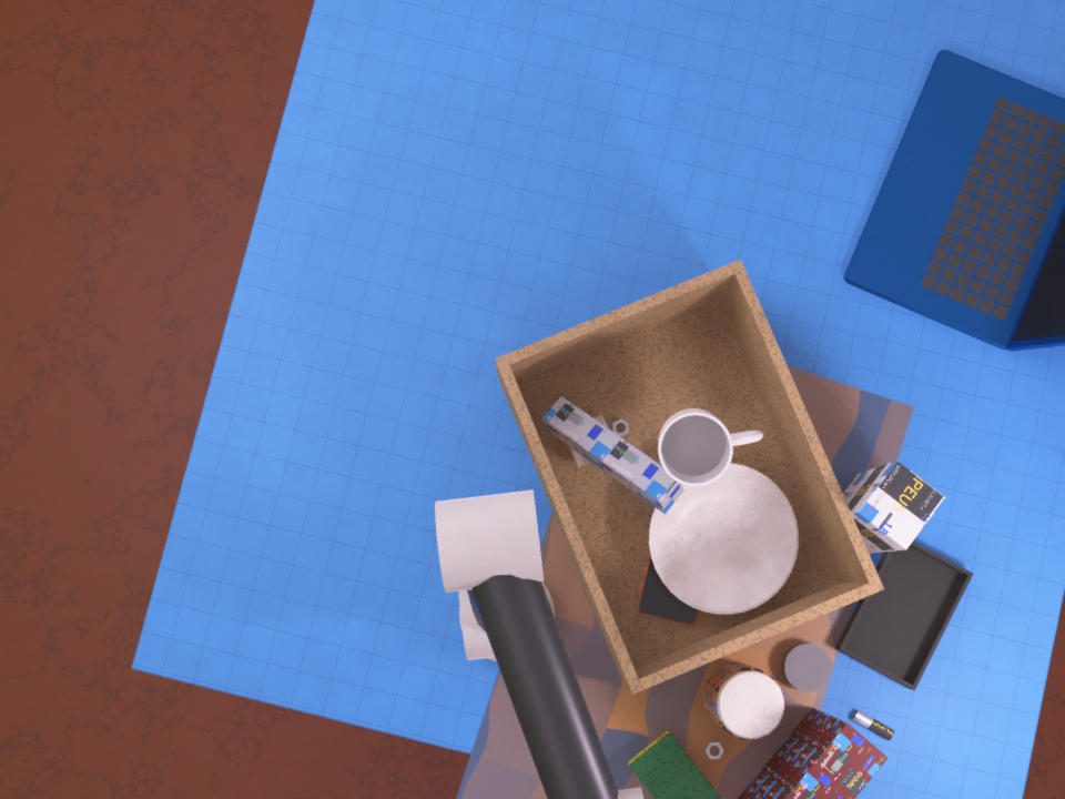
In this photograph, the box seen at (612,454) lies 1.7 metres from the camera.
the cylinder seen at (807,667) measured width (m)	0.06
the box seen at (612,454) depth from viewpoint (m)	1.7
